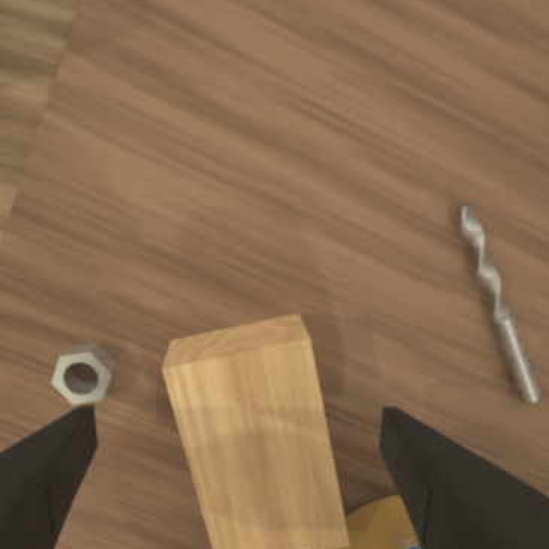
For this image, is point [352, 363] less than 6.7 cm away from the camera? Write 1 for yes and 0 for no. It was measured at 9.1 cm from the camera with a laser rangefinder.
0

